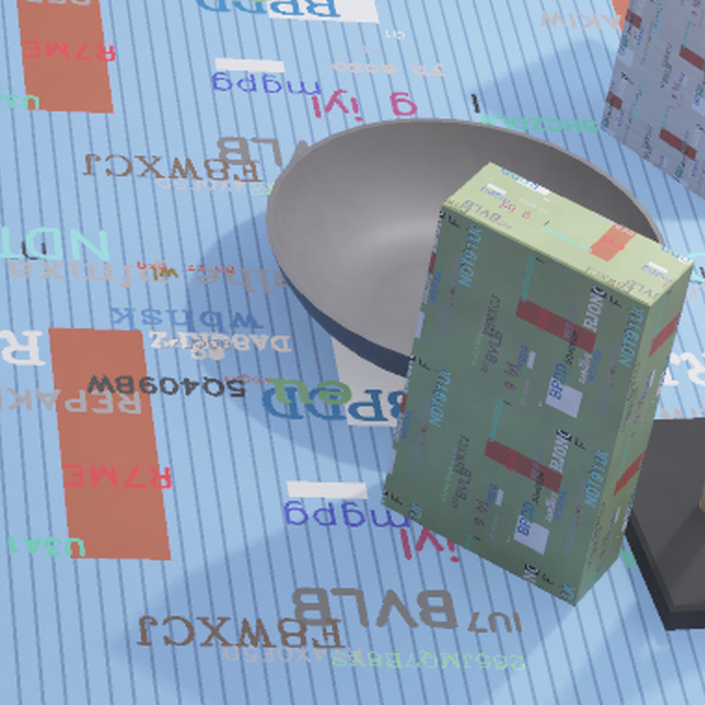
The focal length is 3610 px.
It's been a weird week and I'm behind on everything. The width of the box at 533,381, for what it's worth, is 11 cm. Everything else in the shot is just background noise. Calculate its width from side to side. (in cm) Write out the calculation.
Real span ≈ 11.0 cm, as given
Answer: 11.0 cm
